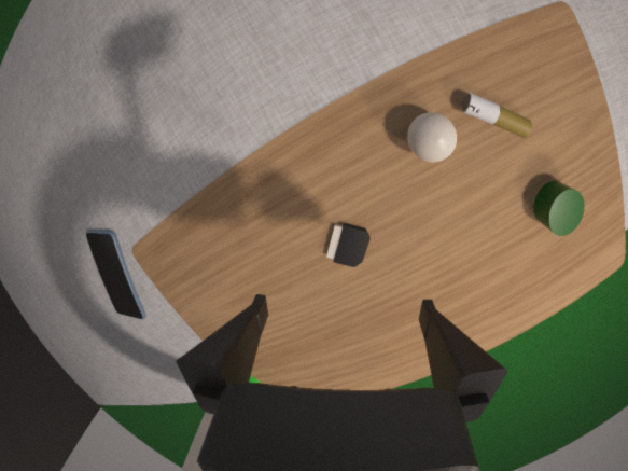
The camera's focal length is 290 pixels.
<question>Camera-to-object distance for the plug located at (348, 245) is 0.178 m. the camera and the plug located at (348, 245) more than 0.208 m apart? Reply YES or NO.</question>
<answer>NO</answer>
